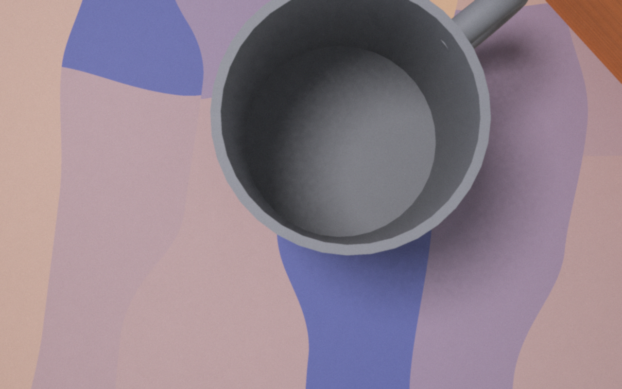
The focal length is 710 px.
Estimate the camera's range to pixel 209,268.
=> approx. 27.9 centimeters
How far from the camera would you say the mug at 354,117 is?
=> approx. 27.7 centimeters
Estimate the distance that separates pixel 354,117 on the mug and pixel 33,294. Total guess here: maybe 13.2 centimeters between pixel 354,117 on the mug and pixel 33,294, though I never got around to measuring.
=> approx. 14.4 centimeters
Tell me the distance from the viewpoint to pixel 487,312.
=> approx. 27.9 centimeters
